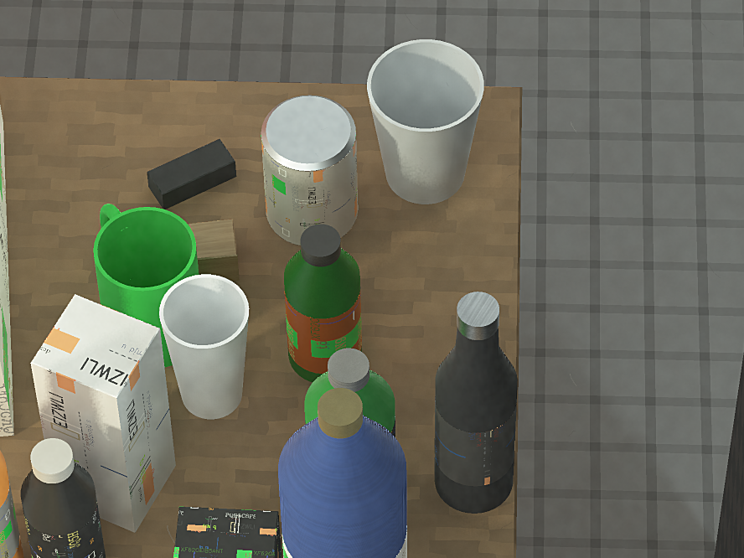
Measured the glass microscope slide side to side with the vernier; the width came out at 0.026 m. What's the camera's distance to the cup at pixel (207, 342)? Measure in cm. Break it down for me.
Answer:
Real size ≈ 5.9 cm
Edges: (167, 346), (245, 346)
Size in the image = 245 − 167 = 78 px
Focal length ≈ 3350 px
Distance = focal length × real size ÷ size in the image = 3350 × 5.9 ÷ 78 = 253.4 cm
